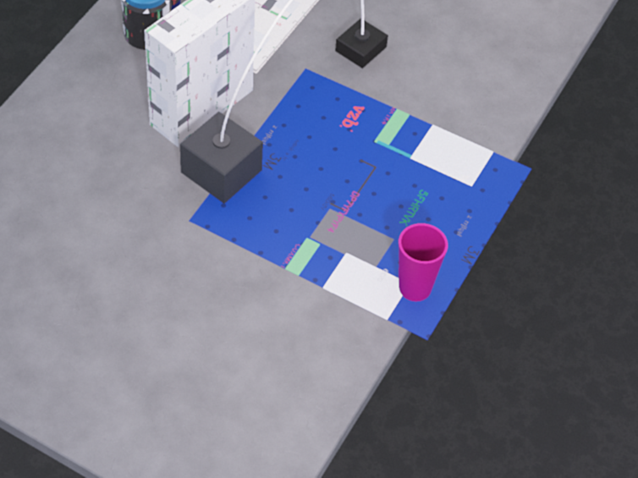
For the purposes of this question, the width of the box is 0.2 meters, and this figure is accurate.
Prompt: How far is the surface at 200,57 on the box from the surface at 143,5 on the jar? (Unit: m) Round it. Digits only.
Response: 0.2

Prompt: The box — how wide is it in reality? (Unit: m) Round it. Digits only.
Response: 0.2

